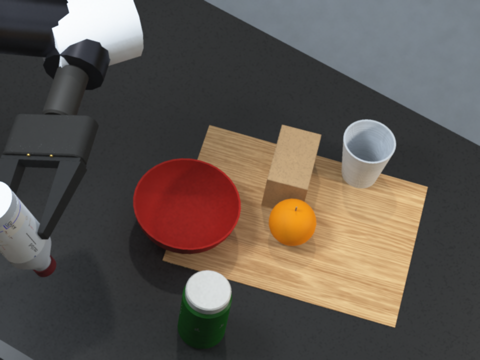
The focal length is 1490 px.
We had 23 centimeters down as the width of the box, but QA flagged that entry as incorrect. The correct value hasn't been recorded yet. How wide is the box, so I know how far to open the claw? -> The width of the box is 6 centimeters.
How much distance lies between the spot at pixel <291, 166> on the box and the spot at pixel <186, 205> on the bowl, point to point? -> The straight-line distance between the spot at pixel <291, 166> on the box and the spot at pixel <186, 205> on the bowl is 17 centimeters.
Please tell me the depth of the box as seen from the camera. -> The camera is separated from the box by 229 centimeters.
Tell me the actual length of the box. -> The span of the box along its longest direction is 12 centimeters.
